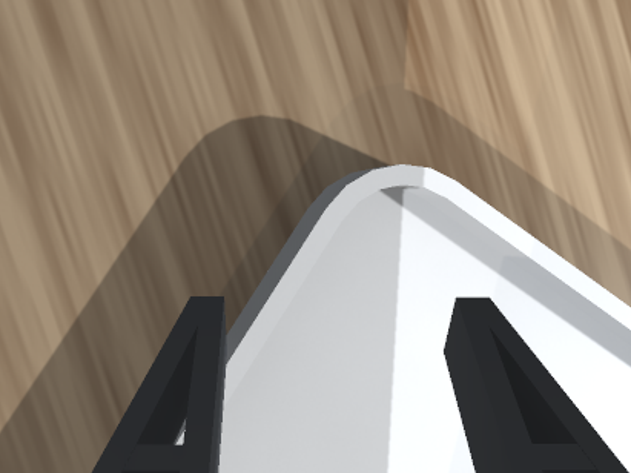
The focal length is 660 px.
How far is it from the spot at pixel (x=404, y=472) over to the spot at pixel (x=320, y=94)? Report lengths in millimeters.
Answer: 95 millimetres
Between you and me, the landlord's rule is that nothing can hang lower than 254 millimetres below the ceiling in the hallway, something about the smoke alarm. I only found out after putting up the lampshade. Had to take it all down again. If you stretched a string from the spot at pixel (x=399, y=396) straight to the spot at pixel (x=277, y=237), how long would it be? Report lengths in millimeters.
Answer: 50 millimetres
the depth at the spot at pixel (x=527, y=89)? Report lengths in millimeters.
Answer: 174 millimetres
